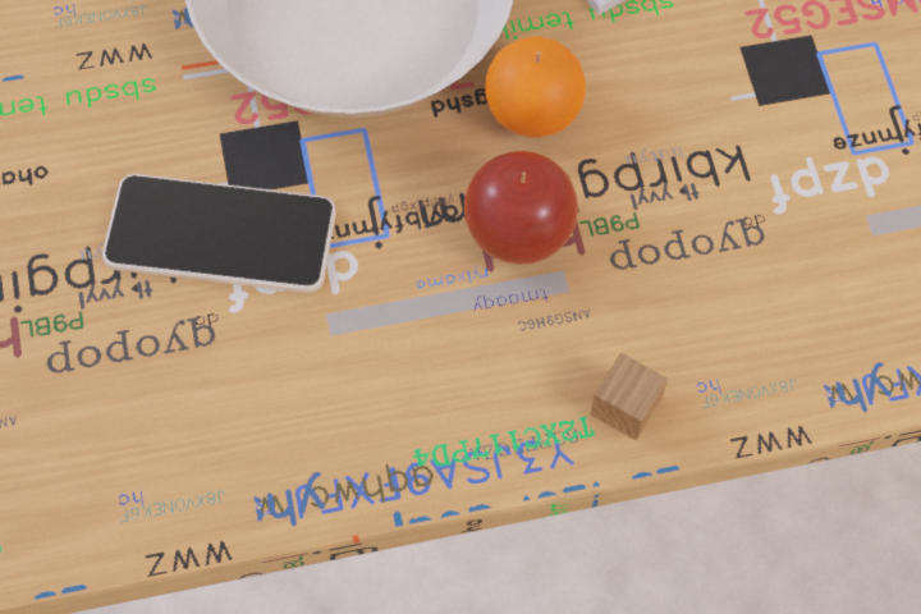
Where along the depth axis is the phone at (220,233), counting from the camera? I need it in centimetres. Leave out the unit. 121.4
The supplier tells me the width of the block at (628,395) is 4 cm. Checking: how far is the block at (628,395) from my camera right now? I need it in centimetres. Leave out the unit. 119.3
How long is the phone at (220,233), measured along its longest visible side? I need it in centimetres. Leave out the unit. 15.9
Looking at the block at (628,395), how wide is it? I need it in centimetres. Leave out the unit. 4
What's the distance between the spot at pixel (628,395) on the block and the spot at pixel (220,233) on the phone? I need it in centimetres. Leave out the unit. 32
